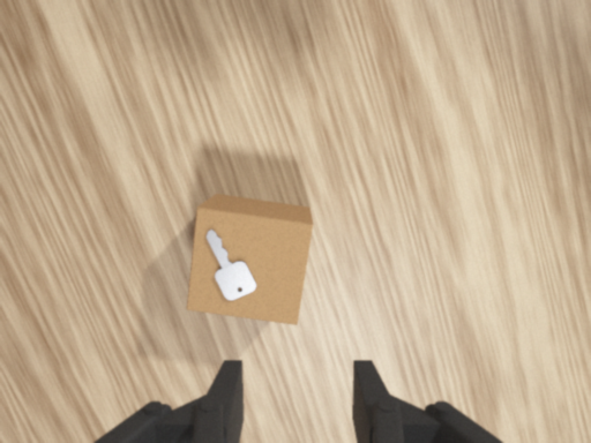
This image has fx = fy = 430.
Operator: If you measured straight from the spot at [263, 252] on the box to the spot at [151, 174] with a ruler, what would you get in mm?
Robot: 127 mm
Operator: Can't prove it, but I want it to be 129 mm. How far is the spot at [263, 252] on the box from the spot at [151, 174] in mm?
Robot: 127 mm
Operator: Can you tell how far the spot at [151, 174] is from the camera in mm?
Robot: 348 mm
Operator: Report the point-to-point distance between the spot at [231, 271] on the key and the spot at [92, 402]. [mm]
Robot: 216 mm
